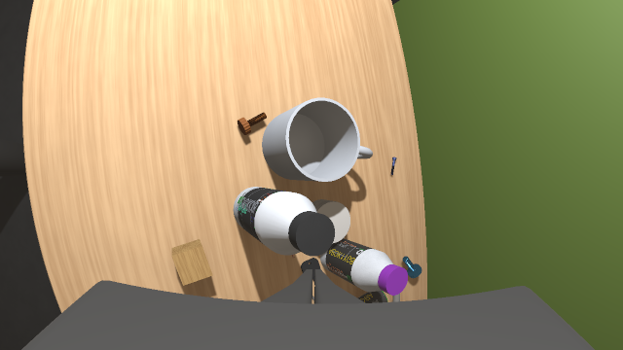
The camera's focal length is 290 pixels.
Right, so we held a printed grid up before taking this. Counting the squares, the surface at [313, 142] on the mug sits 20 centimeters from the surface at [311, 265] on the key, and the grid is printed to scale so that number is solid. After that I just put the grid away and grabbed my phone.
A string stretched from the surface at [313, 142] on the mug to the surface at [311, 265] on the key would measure 20 centimeters.
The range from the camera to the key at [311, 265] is 46 centimeters.
